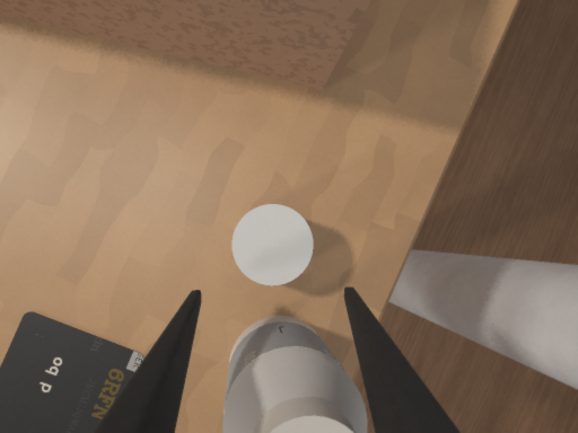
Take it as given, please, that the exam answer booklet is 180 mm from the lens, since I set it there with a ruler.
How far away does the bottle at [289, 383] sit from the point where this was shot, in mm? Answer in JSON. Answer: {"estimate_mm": 133}
